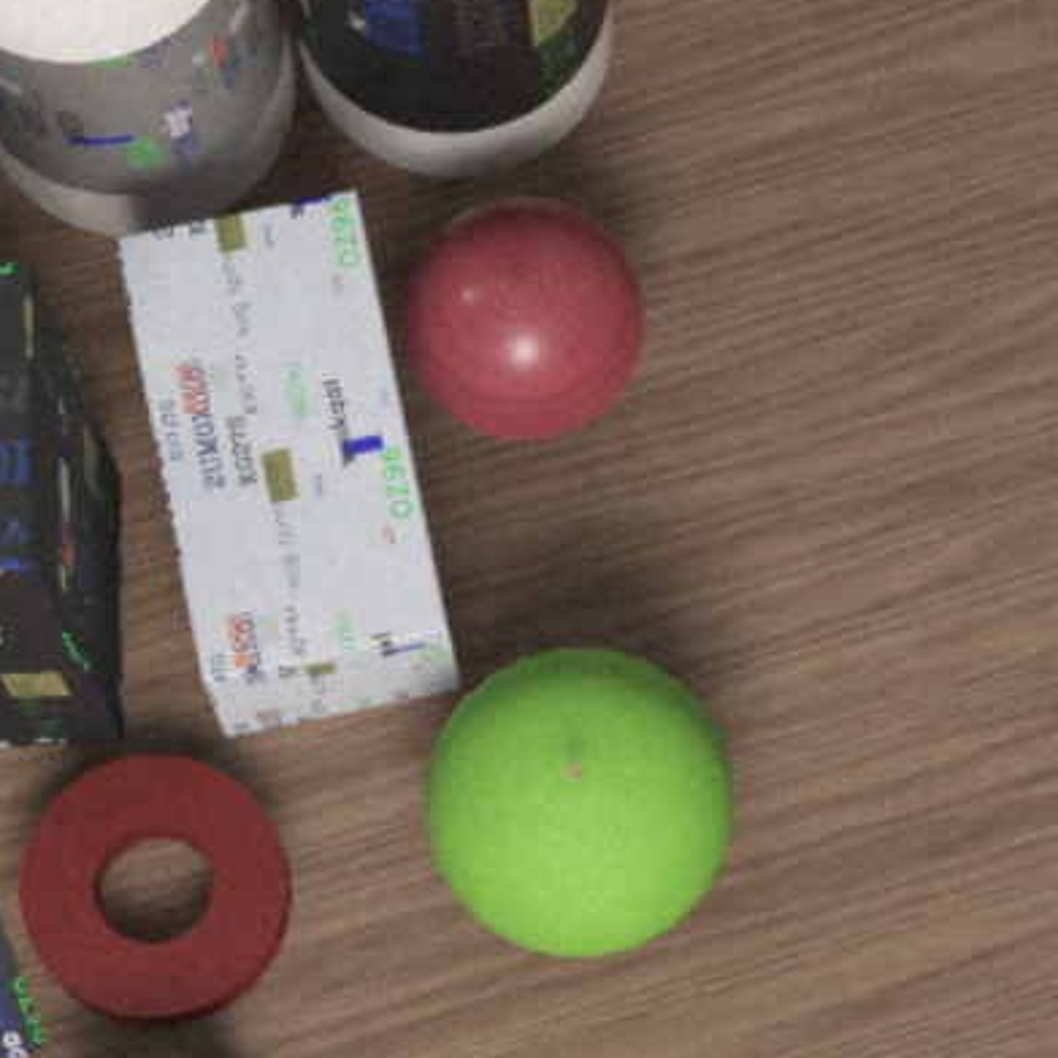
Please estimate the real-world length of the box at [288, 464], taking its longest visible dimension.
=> The true length of the box at [288, 464], not its pixel size, is 0.14 metres.
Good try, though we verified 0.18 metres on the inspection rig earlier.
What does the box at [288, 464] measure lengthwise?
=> The true length of the box at [288, 464], not its pixel size, is 0.18 metres.
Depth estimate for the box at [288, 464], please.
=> The camera sees the box at [288, 464] at a depth of 1.97 metres.
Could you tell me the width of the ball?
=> The physical width of the ball comes out to 0.08 metres.
